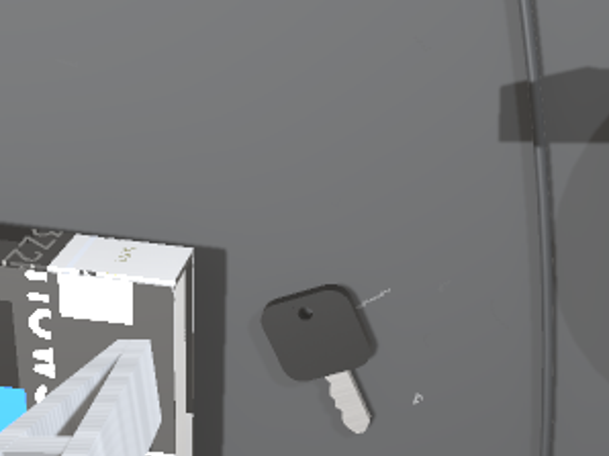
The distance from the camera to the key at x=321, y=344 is 0.242 m.
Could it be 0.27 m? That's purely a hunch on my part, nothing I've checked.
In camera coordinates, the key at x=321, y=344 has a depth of 0.242 m.
